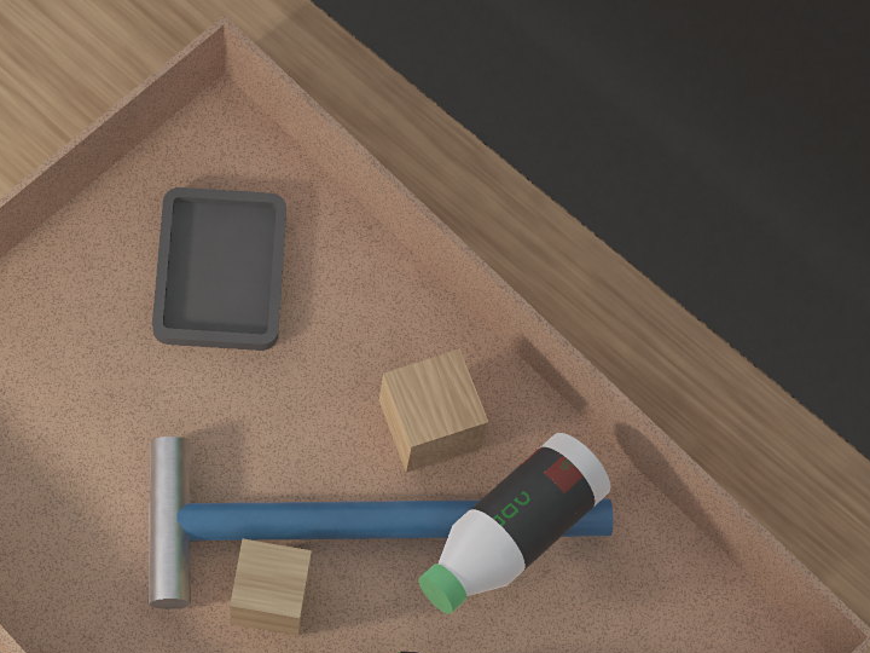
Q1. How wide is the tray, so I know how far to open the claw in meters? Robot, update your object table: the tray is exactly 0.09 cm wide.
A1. 0.09 cm can't be right. It looks like about 0.09 m.

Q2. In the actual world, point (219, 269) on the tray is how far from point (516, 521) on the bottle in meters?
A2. The distance is about 0.29 m.

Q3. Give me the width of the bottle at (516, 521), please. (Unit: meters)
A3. My estimate is 0.05 m.

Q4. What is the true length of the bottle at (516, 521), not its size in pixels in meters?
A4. 0.14 m, roughly.

